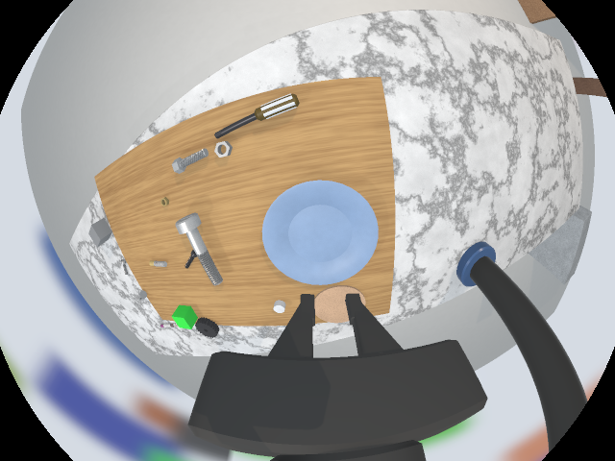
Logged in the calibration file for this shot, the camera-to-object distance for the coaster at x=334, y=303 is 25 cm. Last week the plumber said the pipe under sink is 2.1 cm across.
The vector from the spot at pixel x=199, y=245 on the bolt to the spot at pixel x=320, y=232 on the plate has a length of 13.3 cm.
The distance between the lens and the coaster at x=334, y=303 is 25 cm.
